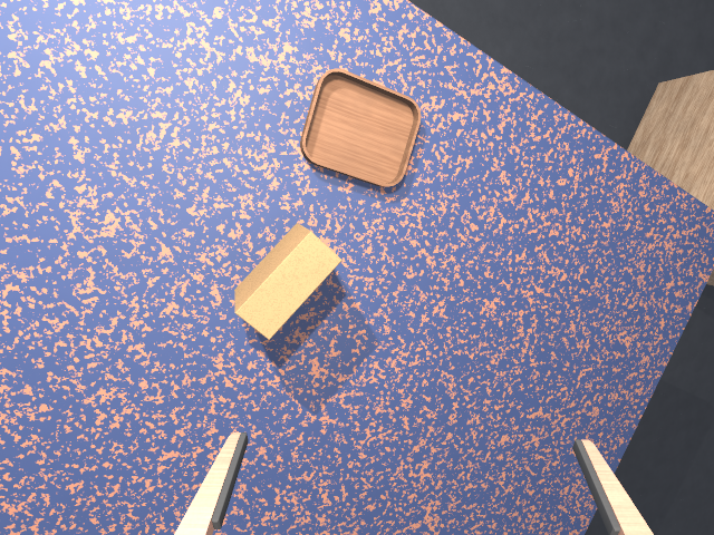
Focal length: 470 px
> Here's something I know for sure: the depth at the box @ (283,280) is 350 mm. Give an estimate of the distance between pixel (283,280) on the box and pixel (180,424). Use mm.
189 mm
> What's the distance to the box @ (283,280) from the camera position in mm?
350 mm
